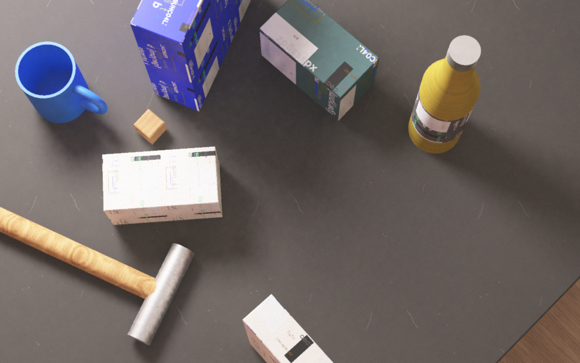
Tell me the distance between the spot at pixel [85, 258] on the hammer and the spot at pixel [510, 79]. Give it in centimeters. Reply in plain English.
It's about 52.5 cm.
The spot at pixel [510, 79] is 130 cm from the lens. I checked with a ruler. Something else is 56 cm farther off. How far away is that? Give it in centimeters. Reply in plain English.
That comes to 186 cm.
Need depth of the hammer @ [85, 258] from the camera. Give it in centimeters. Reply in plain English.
121.6 cm.
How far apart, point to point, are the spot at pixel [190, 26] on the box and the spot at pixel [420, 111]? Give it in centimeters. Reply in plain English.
I get 27.2 cm.
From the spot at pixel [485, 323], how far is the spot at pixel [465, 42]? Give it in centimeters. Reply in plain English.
Straight line: 34.4 cm.
